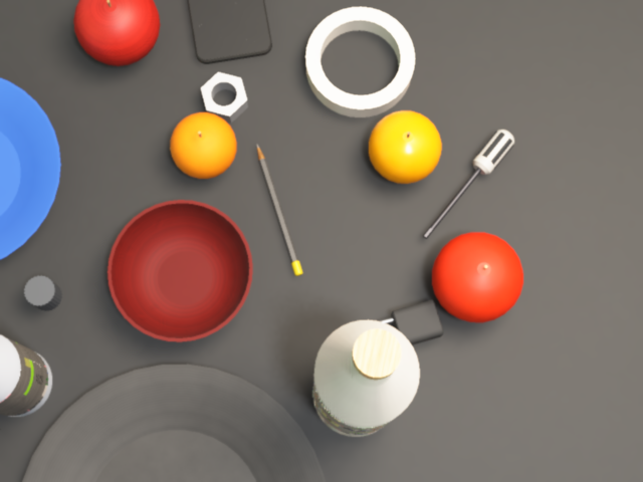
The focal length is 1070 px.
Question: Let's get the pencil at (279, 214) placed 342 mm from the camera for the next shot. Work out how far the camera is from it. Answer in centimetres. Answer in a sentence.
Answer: I'd say 98.2 cm.

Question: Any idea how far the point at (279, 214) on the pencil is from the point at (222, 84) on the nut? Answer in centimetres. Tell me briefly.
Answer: About 13.5 cm.

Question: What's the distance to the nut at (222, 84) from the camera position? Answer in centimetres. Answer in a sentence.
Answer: It's 100.3 cm away.

